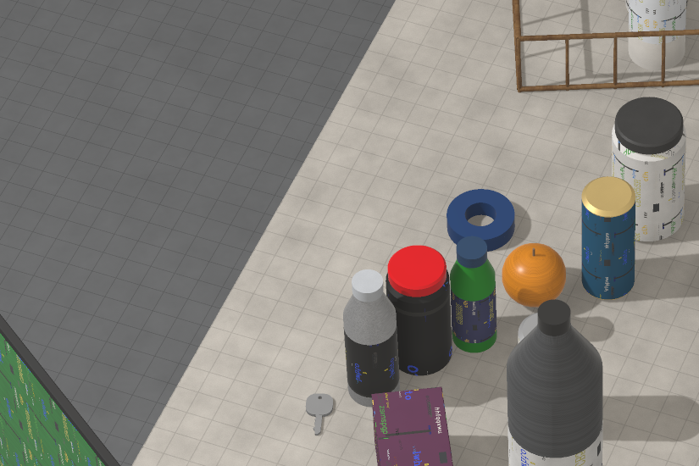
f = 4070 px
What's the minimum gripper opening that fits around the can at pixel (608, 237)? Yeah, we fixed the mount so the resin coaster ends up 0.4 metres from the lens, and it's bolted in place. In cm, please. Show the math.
Distance ≈ 401.1 cm
Opposite edges: (581, 238), (635, 238)
Size in pixels = 635 - 581 = 54 px
Actual size = distance · size in pixels / focal length = 401.1 · 54 / 4070 = 5.3 cm
